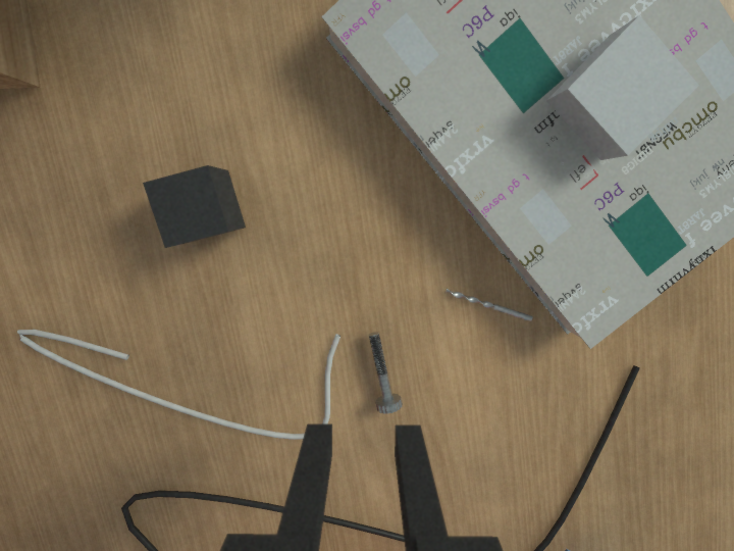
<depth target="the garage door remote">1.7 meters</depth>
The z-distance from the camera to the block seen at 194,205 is 0.19 meters.
